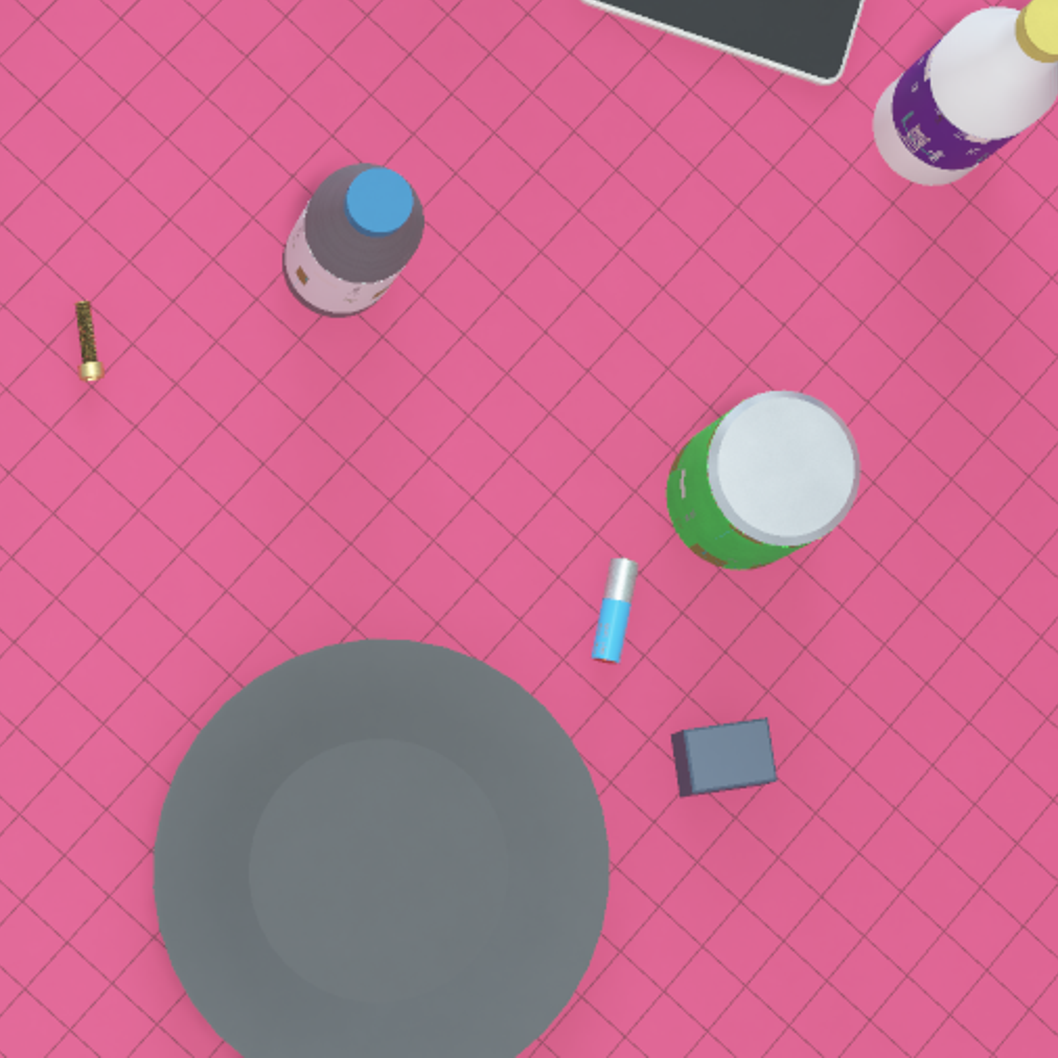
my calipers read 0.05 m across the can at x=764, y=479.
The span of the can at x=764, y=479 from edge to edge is 0.05 m.
